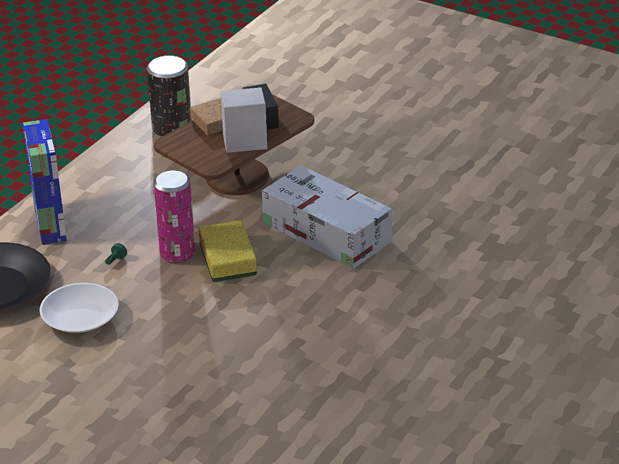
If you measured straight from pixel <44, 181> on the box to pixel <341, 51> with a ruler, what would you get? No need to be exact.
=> 0.7 m.
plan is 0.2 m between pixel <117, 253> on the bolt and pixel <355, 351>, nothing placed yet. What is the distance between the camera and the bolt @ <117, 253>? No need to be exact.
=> 2.6 m.
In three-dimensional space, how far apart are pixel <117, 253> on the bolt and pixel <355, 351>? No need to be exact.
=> 0.4 m.
